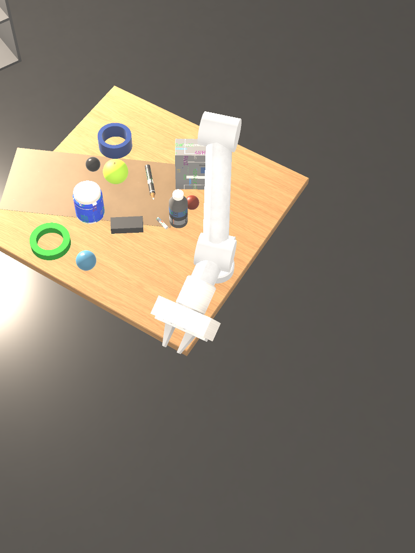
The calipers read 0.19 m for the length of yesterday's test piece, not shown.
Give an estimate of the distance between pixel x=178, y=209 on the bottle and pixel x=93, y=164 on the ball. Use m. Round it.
0.3 m
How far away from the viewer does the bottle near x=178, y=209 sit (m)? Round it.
2.4 m
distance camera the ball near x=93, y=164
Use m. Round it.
2.5 m
